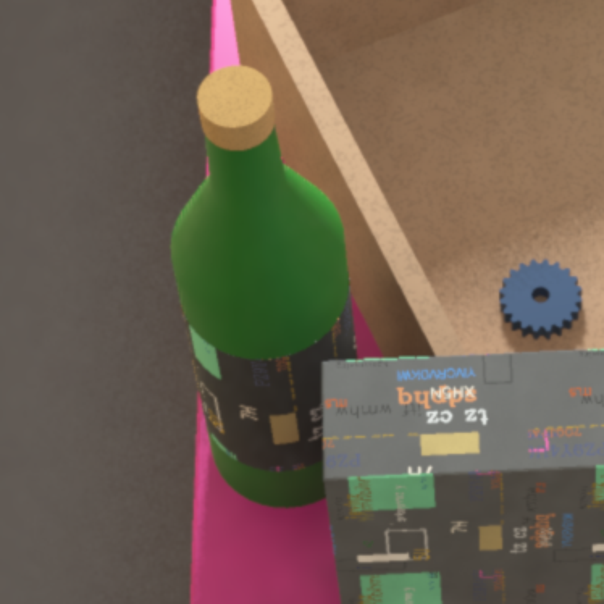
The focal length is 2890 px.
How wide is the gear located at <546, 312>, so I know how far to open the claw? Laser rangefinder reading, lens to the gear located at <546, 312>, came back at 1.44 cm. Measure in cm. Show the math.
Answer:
1.44 cm can't be right, so I'll go by the picture.
Depth ≈ 144.2 cm
Edge pixels: (499, 304), (581, 294)
Apparent size = √((581 − 499)² + (304 − 294)²) = 83 px
Real size = depth × apparent size ÷ focal length = 144.2 × 83 ÷ 2890 = 4.1 cm
